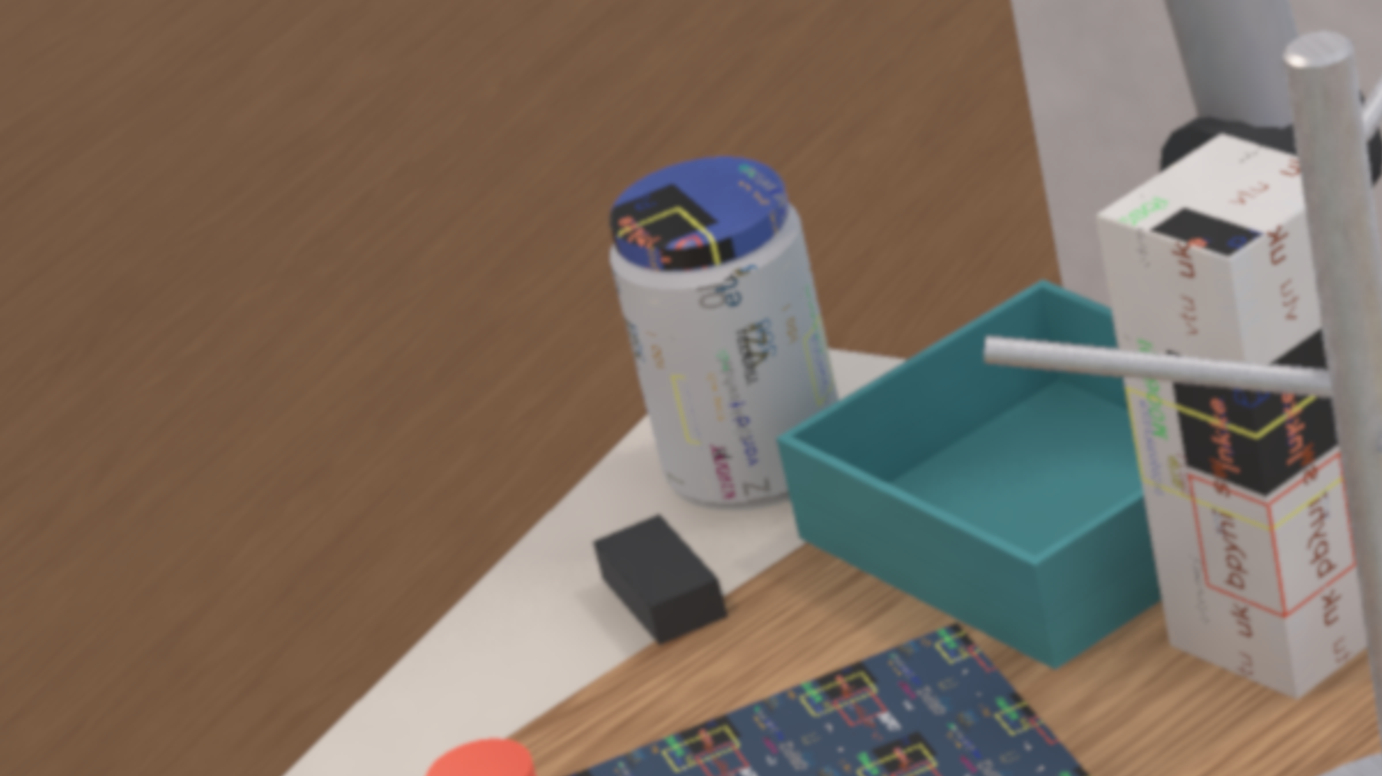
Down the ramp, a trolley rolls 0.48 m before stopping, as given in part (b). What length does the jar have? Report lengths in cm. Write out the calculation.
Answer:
Depth ≈ 177.9 cm
Endpoints: (685, 162), (770, 501)
Size in pixels = √((770 − 685)² + (501 − 162)²) = 349 px
Focal length ≈ 4080 px
Physical size = depth × size in pixels ÷ focal length = 177.9 × 349 ÷ 4080 = 15.2 cm
